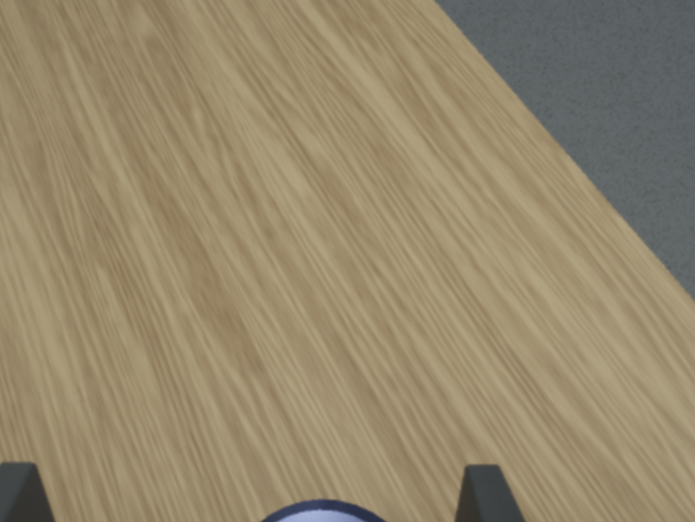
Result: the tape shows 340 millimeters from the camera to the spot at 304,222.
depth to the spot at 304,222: 340 millimeters
